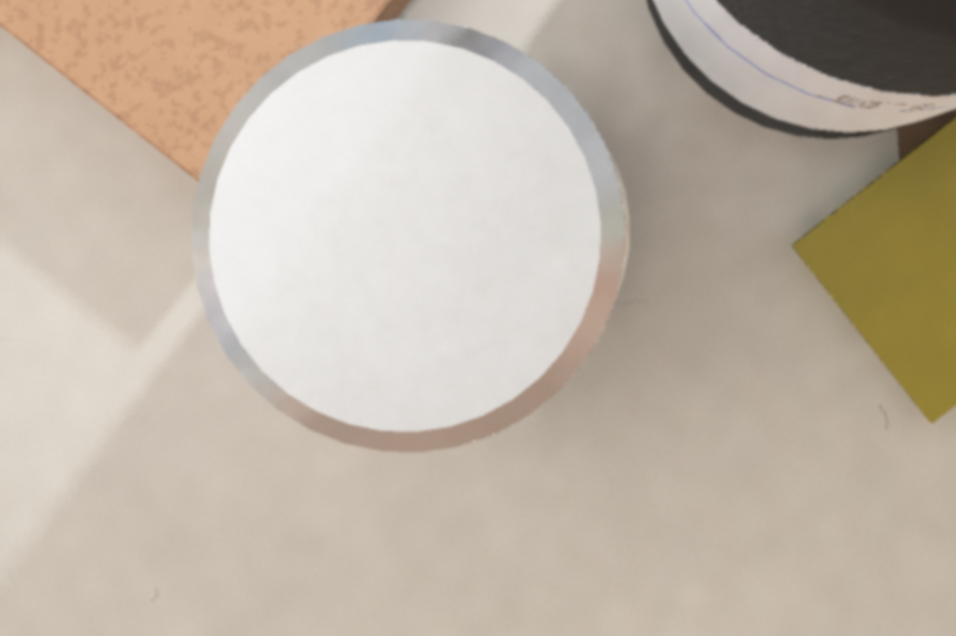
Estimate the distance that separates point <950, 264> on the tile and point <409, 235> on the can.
0.149 meters
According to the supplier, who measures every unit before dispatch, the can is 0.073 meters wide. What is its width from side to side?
0.073 meters
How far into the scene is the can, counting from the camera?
0.319 meters
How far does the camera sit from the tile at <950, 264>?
0.422 meters
